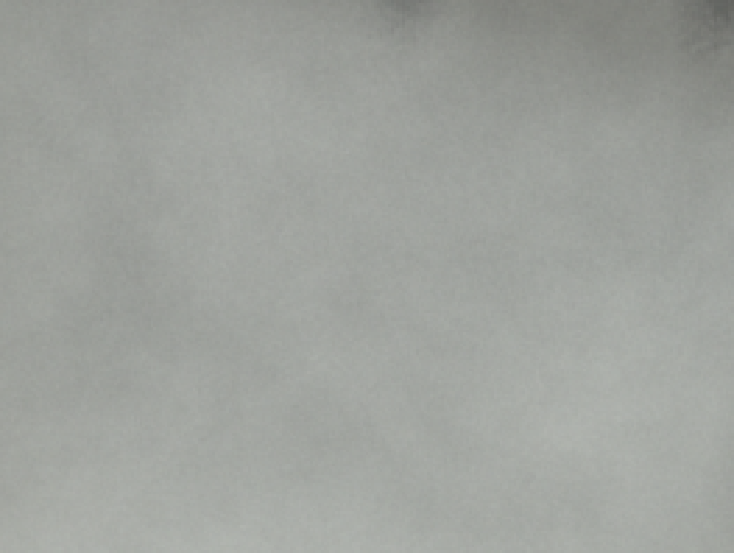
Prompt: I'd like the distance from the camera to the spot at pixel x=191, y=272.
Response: About 19.5 cm

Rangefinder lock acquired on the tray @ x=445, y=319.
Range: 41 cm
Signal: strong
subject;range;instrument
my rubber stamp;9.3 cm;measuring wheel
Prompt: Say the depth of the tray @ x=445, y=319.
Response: 41 cm

